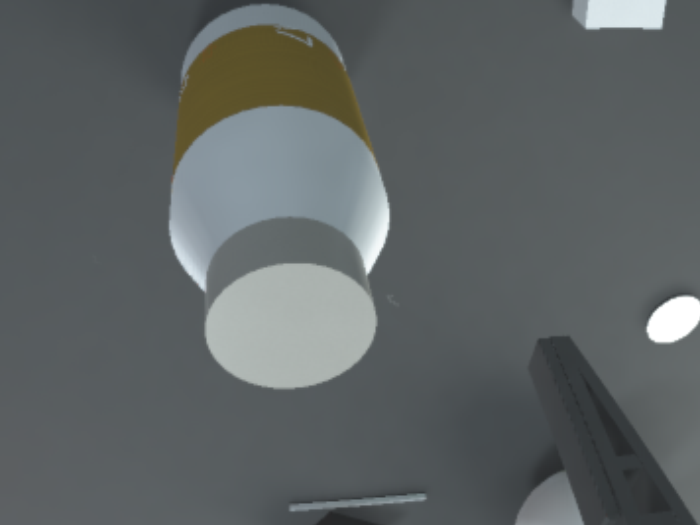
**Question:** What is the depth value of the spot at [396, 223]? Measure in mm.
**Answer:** 252 millimeters, roughly.

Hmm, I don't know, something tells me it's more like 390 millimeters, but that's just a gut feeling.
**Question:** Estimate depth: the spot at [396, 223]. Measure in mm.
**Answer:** Looks like 252 millimeters.

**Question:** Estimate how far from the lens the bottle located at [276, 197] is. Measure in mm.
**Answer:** Depth: 141 millimeters.

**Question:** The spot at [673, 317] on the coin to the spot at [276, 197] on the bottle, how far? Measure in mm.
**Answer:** Around 212 millimeters, point to point.

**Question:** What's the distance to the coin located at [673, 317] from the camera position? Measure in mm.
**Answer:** 296 millimeters or so.

